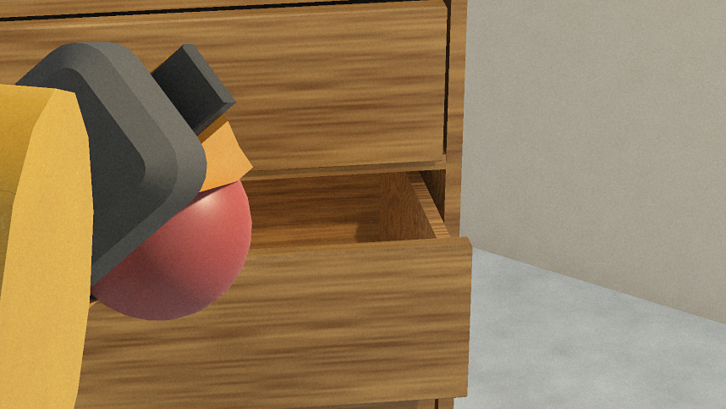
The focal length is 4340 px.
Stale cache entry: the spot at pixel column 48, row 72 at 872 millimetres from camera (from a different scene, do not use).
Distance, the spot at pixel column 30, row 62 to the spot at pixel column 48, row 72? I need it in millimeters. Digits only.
1515

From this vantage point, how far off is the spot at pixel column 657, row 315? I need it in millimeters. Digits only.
3280

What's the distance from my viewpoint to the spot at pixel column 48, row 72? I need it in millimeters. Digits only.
874

